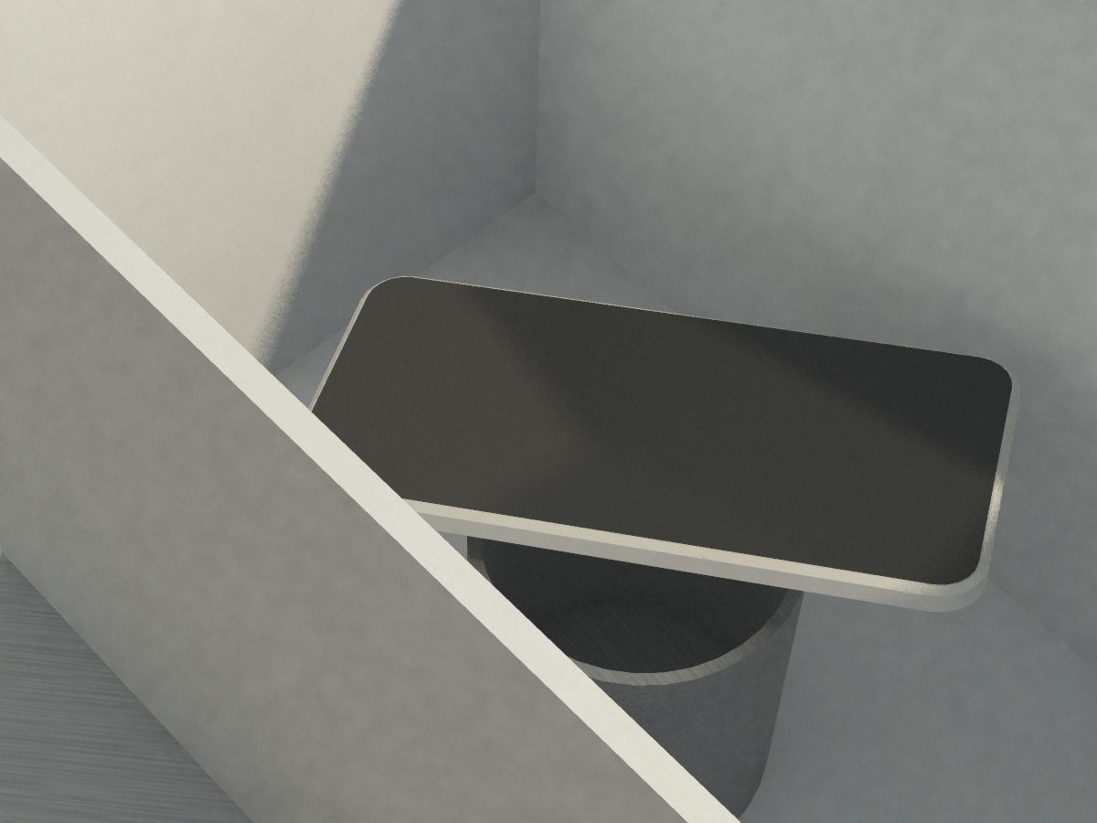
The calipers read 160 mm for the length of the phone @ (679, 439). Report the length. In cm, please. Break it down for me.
Actual size: about 16.0 cm (given)
There's nothing to calculate: the length is 16.0 cm.
